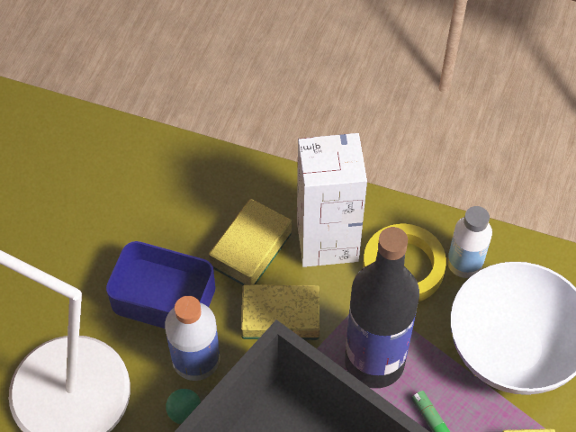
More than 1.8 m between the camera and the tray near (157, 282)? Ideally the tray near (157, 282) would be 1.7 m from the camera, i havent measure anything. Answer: no
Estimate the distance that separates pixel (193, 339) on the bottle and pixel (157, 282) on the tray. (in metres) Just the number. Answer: 0.2
